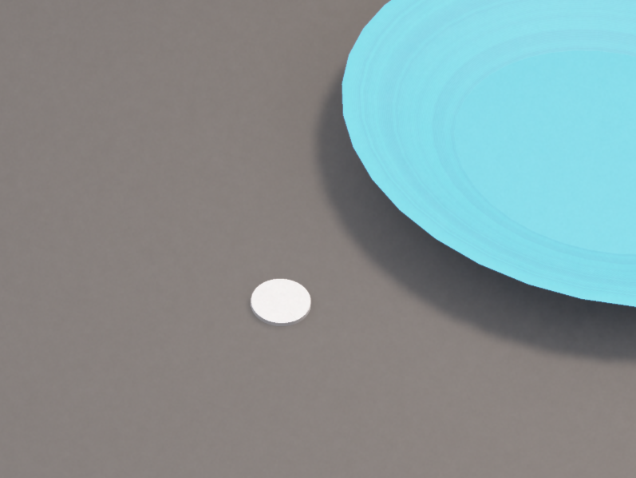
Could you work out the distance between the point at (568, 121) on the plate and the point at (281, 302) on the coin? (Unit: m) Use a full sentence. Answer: The vector from the point at (568, 121) on the plate to the point at (281, 302) on the coin has a length of 0.134 metres.
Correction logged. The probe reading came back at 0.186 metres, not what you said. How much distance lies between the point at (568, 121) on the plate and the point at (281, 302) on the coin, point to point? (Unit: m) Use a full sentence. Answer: Measured in 3D, the distance from the point at (568, 121) on the plate to the point at (281, 302) on the coin is 0.186 metres.
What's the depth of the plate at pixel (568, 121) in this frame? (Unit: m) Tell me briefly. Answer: The depth of the plate at pixel (568, 121) is 0.77 metres.
